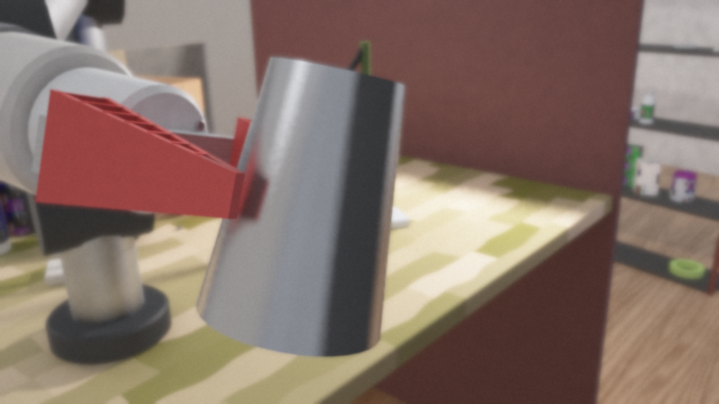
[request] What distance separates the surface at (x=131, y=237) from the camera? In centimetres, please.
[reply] Approx. 70.7 cm
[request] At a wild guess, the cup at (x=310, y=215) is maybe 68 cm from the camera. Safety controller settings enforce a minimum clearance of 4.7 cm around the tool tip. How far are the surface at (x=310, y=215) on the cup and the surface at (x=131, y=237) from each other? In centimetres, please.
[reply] Approx. 56.8 cm
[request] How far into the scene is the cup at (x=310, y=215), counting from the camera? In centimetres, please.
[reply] Approx. 19.3 cm
